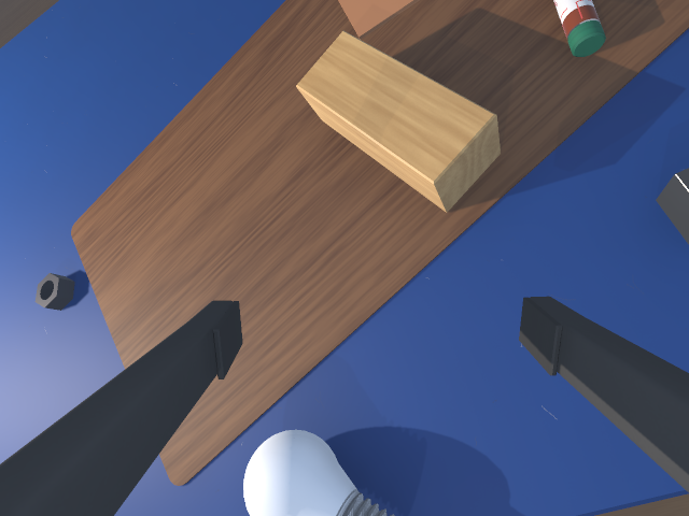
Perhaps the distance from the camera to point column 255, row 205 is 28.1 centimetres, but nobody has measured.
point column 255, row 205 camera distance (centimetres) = 28.5
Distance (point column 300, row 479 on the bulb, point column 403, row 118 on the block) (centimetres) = 18
